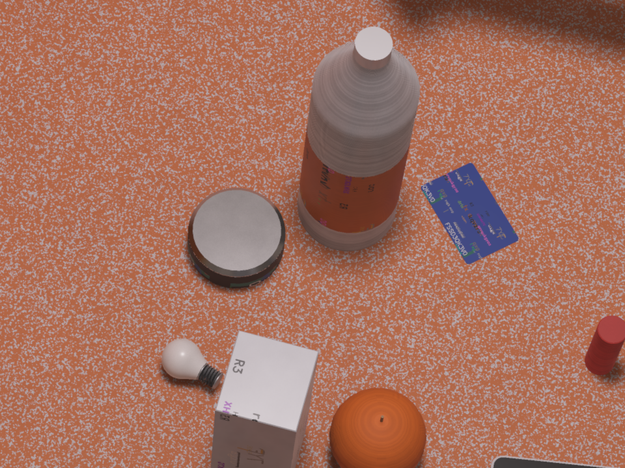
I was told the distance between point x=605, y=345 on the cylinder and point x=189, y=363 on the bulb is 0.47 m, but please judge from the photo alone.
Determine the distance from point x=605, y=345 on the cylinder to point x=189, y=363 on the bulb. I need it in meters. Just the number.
0.35
